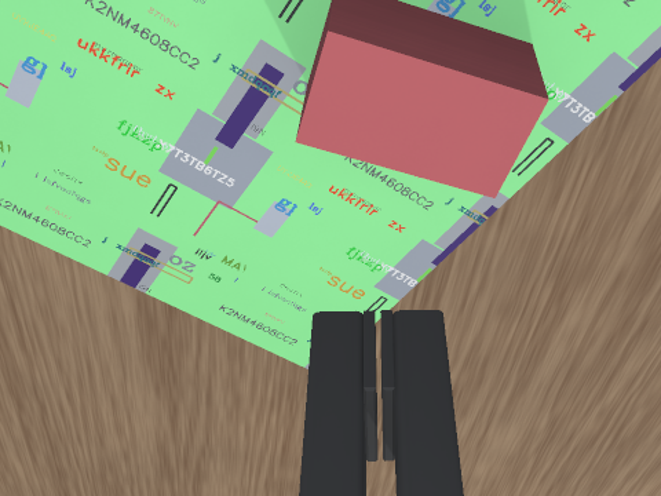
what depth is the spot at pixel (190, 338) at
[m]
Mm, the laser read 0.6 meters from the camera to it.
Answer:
0.6
